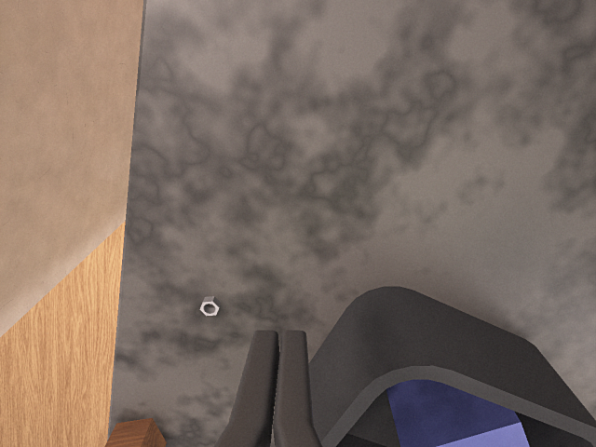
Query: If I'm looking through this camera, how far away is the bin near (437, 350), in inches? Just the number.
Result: 6.3
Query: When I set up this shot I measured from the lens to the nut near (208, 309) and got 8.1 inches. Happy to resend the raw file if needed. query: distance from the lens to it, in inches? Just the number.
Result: 8.1
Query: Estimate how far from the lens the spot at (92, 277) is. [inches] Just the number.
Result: 50.3
